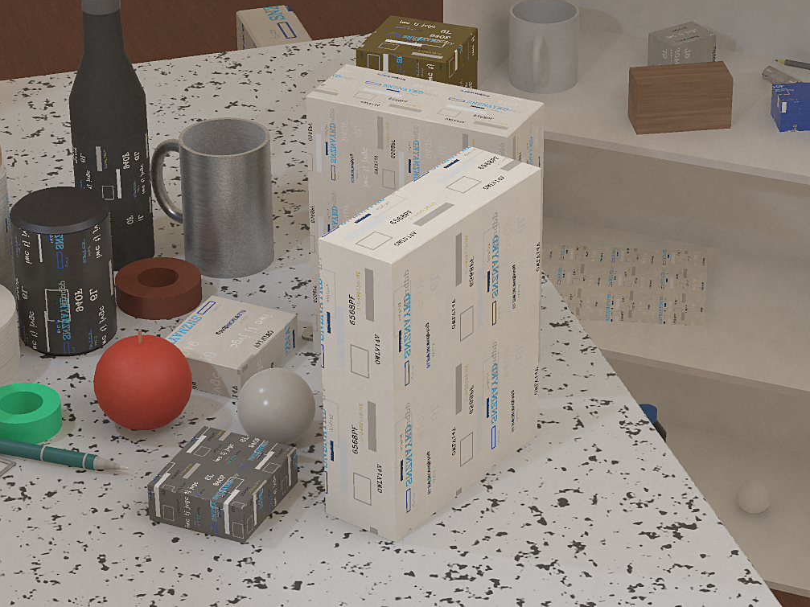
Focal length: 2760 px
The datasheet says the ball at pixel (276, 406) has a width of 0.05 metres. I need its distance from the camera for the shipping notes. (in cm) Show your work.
Actual span = 5.0 cm (from the question)
Endpoints: (239, 396), (314, 413)
Span in the image = √((314 - 239)² + (413 - 396)²) = 77 px
Depth = focal length × actual span / span in the image = 2760 × 5.0 / 77 = 179.2 cm
